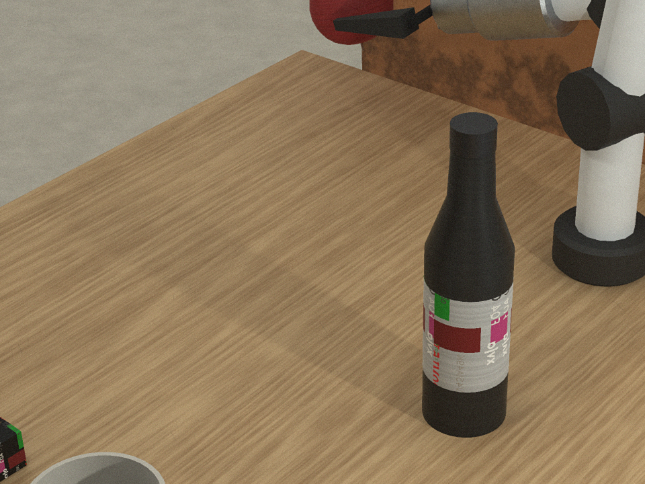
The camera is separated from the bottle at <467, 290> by 941 mm.
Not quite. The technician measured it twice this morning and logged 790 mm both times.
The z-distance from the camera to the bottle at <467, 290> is 790 mm.
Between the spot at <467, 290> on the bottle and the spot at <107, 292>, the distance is 298 mm.
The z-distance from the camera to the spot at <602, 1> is 1008 mm.
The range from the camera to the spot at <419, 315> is 951 mm.
